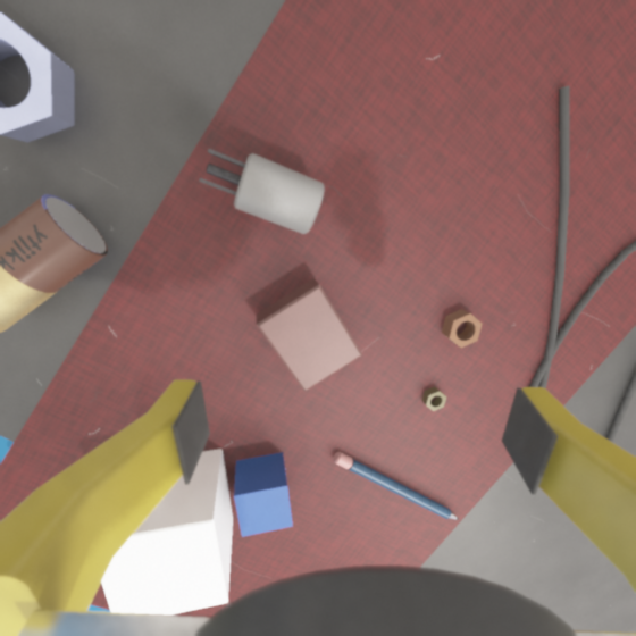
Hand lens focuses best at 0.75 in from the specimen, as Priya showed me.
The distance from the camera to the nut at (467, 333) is 9.1 in.
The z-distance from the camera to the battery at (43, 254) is 6 in.
